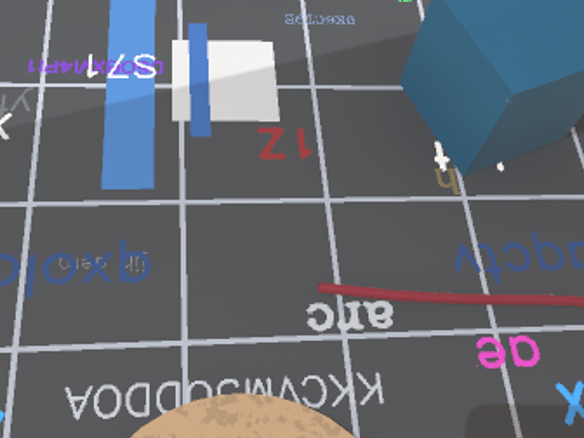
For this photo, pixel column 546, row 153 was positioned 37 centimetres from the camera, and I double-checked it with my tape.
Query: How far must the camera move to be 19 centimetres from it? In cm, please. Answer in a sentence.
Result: That comes to 18 centimetres.
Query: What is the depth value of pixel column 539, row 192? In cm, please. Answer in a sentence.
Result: The scene depth at pixel column 539, row 192 is 36 centimetres.
